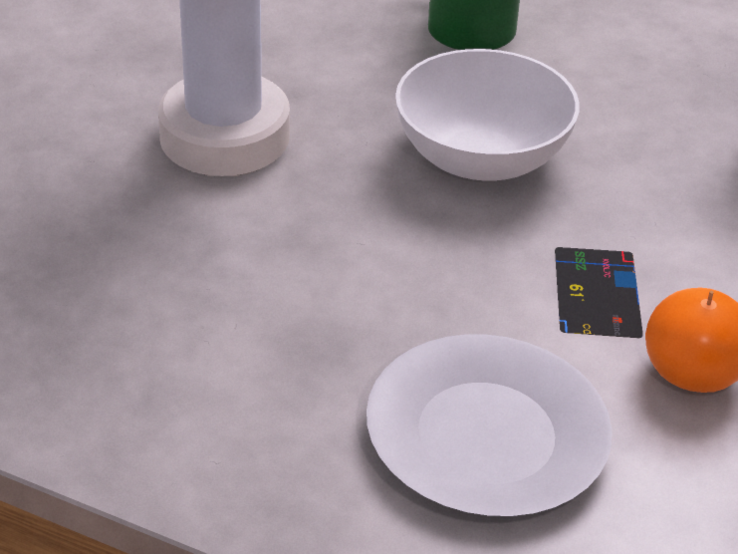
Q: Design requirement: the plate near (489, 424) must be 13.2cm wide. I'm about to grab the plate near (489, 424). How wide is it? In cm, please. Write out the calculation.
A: Depth ~ 90.7 cm
Edge pixels: (367, 407), (610, 442)
Size in the image = sqrt((610 - 367)**2 + (442 - 407)**2) = 246 px
Focal length ~ 1490 px
Actual size = depth * size in the image / focal length = 90.7 * 246 / 1490 = 15.0 cm
